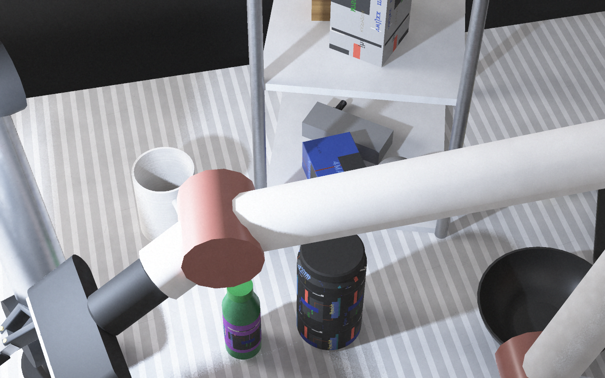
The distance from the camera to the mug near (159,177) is 1.391 m.
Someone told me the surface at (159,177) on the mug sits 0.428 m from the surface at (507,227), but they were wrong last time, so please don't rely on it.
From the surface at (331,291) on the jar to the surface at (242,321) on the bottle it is 0.111 m.
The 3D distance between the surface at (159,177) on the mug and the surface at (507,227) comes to 0.466 m.
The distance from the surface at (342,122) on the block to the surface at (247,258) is 0.594 m.
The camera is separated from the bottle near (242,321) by 1.21 m.
